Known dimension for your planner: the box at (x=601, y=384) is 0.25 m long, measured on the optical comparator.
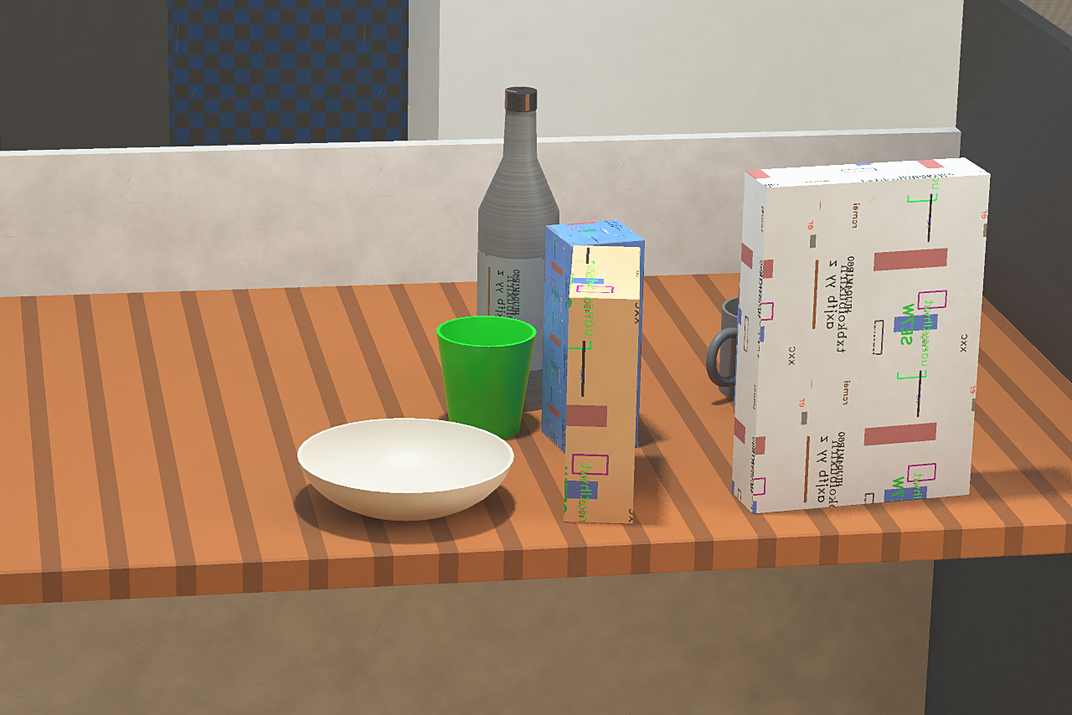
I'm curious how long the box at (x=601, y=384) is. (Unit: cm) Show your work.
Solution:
Real size = 25.0 cm (your figure)
There's nothing to calculate: the length is 25.0 cm.
